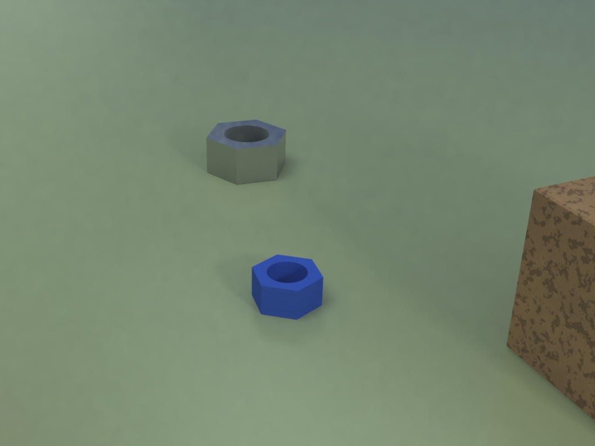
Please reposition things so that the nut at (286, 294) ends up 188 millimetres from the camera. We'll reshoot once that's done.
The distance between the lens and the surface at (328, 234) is 397 millimetres.
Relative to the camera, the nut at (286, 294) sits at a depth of 329 millimetres.
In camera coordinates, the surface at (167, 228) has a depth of 398 millimetres.
